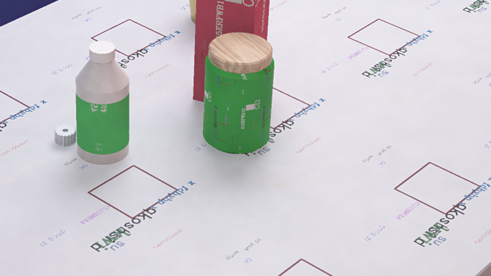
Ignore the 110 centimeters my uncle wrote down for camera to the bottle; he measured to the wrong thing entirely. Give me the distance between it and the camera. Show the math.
Actual size ~ 6.2 cm
Opposite edges: (76, 102), (129, 102)
Size in pixels = 129 - 76 = 53 px
Focal length ~ 1340 px
Depth = focal length * actual size / size in pixels = 1340 * 6.2 / 53 = 156.8 cm
